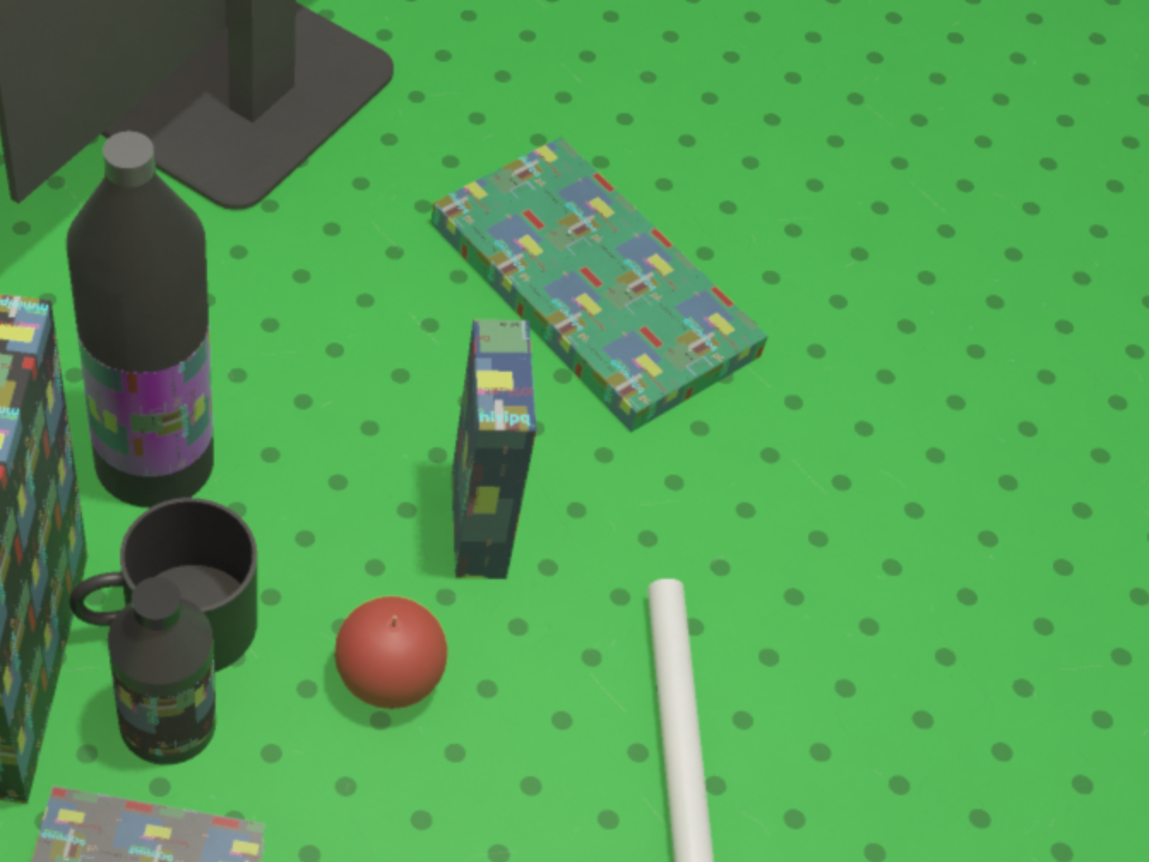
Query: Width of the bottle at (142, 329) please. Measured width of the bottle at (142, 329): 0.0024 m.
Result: Roughly 0.08 m. The 0.0024 m figure must have the wrong number or unit.
